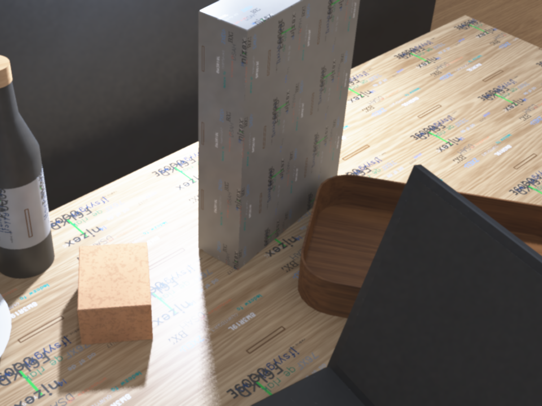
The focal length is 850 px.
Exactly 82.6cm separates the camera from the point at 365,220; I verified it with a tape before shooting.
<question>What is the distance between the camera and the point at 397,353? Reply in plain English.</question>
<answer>That's 61cm.</answer>
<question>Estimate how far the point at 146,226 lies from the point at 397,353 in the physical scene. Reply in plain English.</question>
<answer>29.9cm</answer>
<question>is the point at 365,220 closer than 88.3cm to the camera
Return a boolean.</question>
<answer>True</answer>
